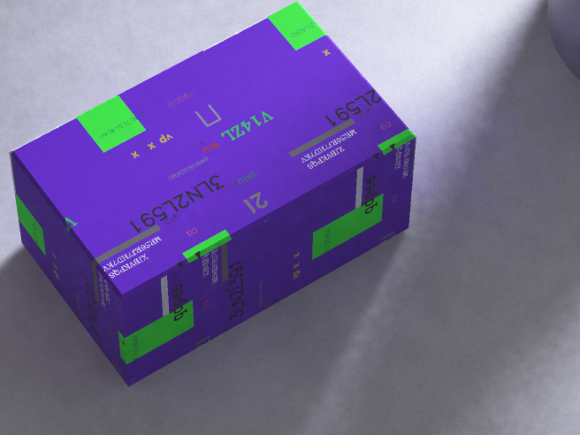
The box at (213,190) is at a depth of 0.581 m.
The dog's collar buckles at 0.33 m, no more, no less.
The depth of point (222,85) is 0.598 m.
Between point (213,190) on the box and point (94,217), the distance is 0.028 m.
